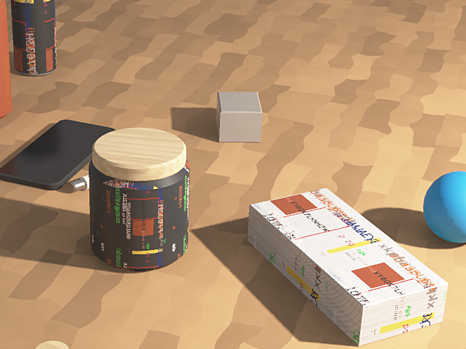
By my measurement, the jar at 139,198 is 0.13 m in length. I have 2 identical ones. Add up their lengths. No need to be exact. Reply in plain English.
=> That comes to 0.26 m.
